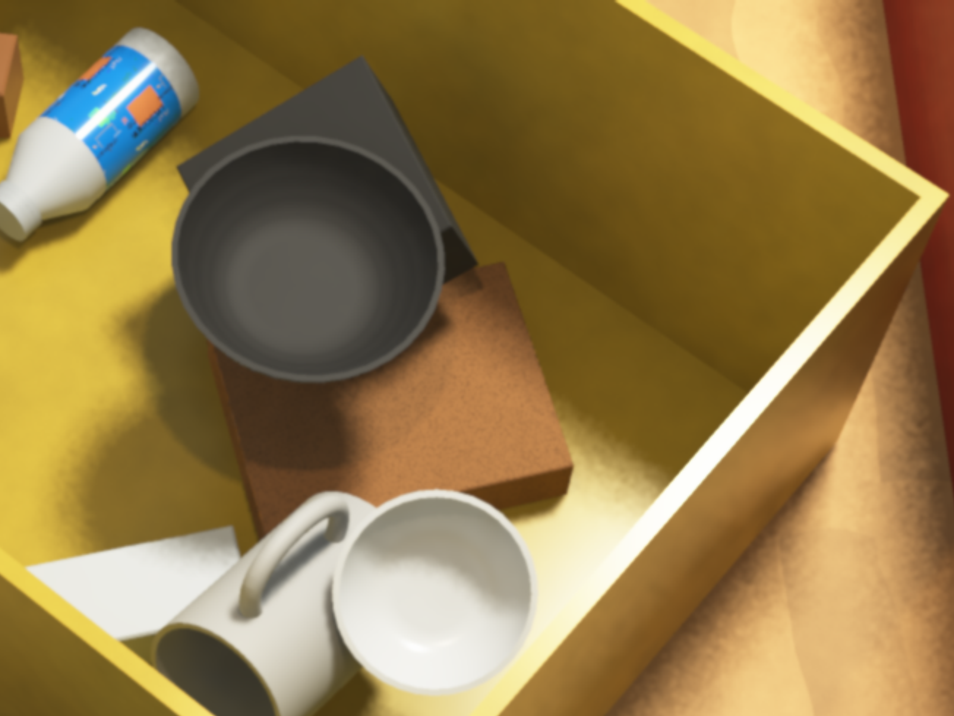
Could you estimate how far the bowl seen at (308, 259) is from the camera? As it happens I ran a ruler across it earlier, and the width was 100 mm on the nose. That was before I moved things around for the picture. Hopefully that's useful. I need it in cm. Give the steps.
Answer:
Real size: about 10.0 cm, as given
Edge pixels: (171, 259), (444, 259)
Apparent size = 444 - 171 = 273 px
Focal length: about 2350 px
Distance from the camera = focal length * real size / apparent size = 2350 * 10.0 / 273 = 86.1 cm
